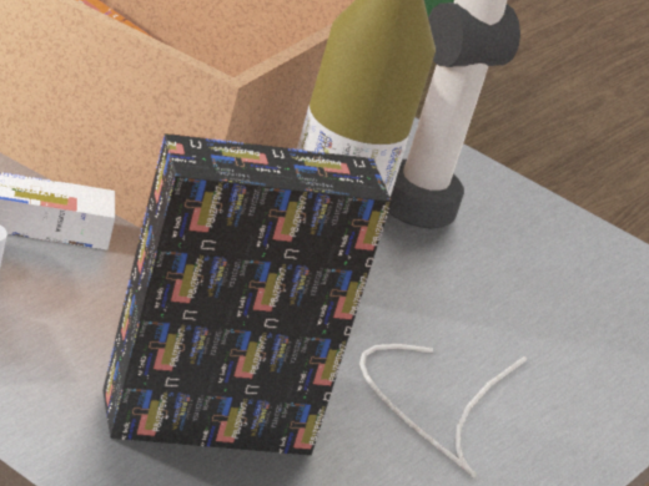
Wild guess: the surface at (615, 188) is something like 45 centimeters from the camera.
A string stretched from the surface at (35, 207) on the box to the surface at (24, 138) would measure 13 centimeters.
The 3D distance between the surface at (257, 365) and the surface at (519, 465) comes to 25 centimeters.
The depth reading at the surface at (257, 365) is 145 centimeters.
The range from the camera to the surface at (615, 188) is 355 centimeters.
